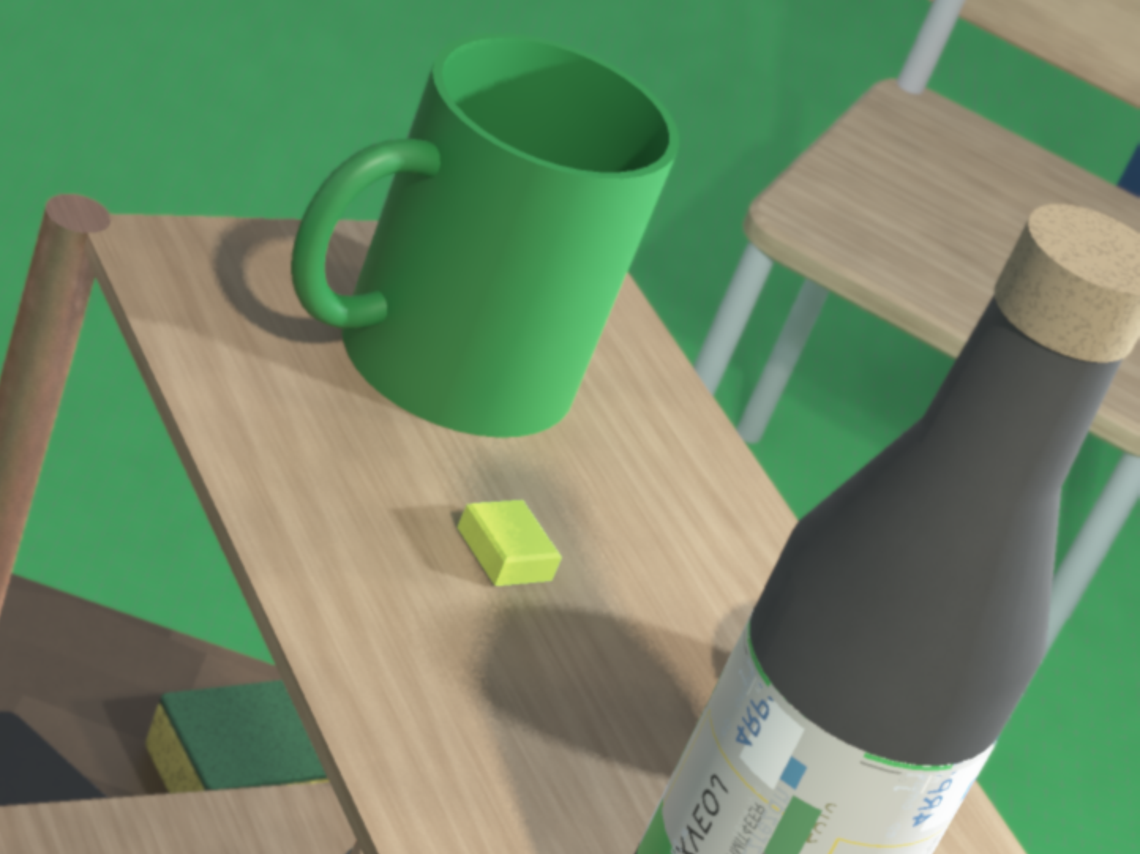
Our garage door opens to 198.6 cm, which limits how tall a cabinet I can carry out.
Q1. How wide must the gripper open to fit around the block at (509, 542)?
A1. 2.1 cm

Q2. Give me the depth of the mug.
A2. 81 cm

